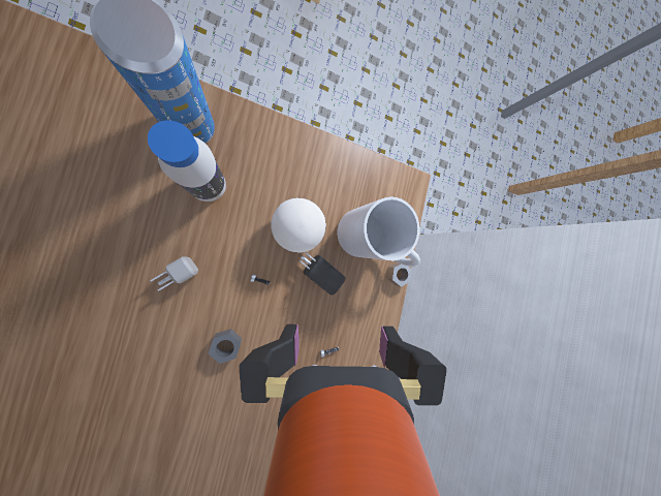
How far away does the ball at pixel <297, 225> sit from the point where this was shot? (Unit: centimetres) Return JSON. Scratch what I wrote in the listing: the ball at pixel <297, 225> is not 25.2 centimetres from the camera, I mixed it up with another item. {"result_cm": 25.6}
